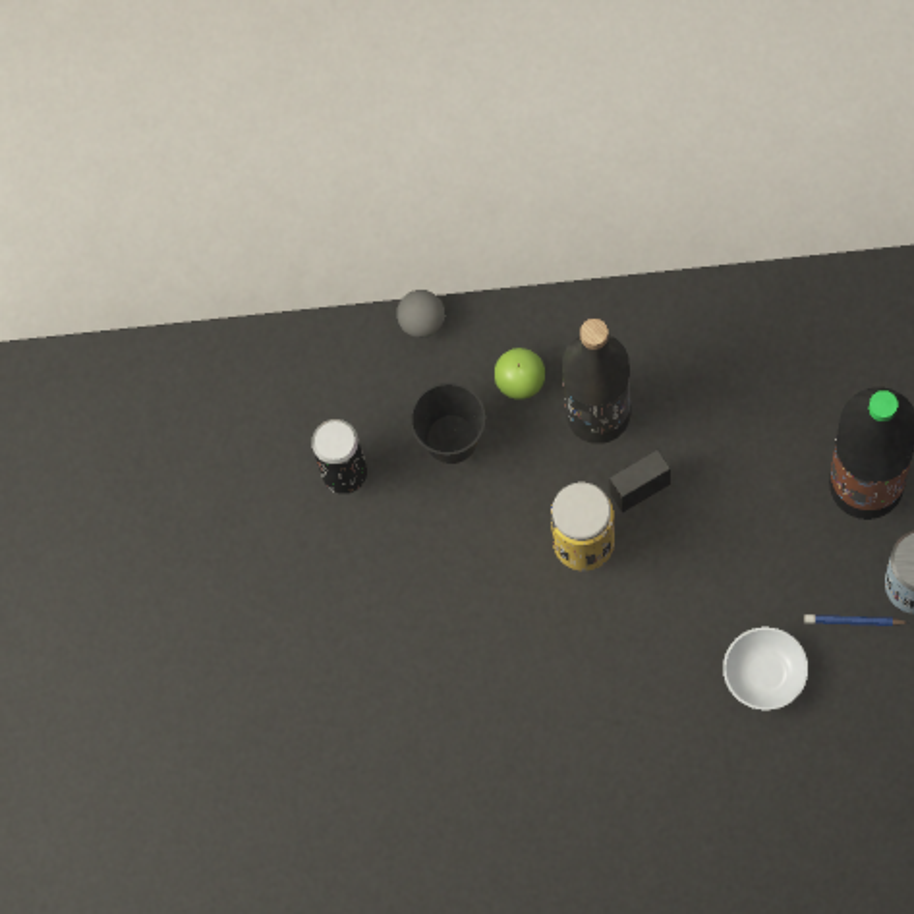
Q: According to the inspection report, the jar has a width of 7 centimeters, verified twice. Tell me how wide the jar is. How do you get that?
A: Real span = 7.0 cm (as stated)
So the width is 7.0 cm.
